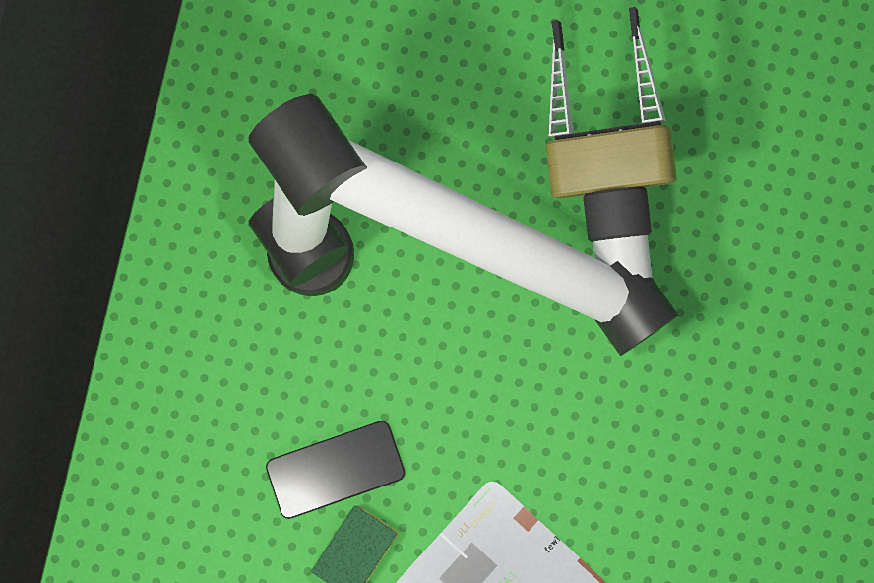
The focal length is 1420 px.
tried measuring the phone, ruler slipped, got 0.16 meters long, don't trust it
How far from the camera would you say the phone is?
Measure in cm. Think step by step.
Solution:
Actual size: about 15.1 cm
Opposite edges: (274, 491), (396, 448)
Size in the image = sqrt((396 - 274)^2 + (491 - 448)^2) = 129 px
Distance from the camera = focal length * actual size / size in the image = 1420 * 15.1 / 129 = 166.2 cm
